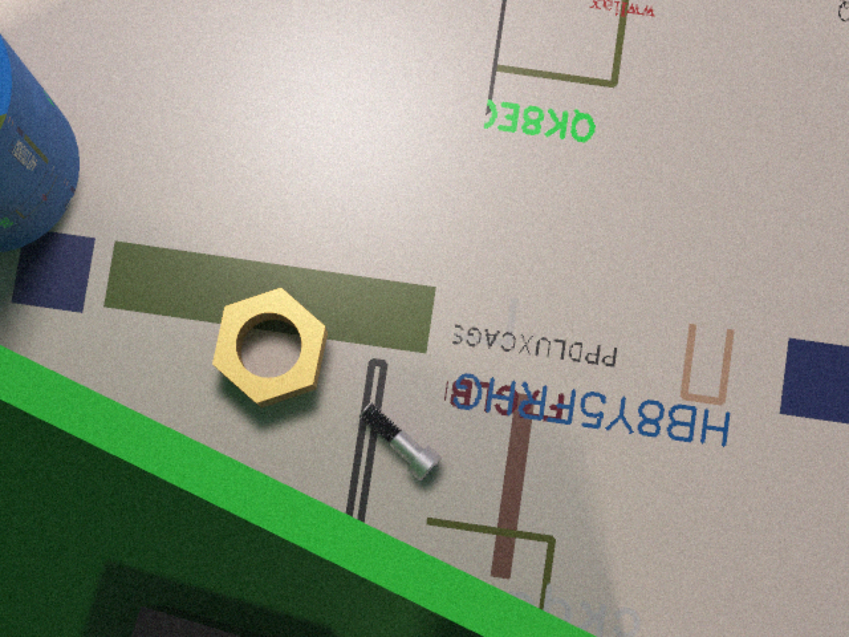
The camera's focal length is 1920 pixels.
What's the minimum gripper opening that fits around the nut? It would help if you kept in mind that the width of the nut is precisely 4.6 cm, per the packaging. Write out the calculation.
Actual span ≈ 4.6 cm (as stated)
There's nothing to calculate: the width is 4.6 cm.
